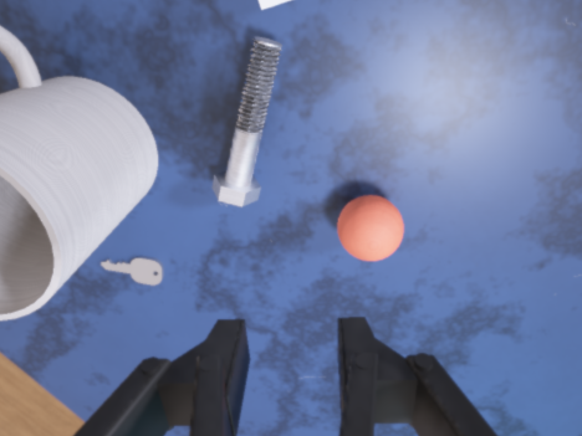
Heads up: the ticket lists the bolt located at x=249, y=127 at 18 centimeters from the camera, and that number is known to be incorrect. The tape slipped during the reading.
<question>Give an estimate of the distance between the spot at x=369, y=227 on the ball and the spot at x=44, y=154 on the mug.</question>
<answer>15.9 centimeters.</answer>
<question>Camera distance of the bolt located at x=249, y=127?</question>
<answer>22.3 centimeters.</answer>
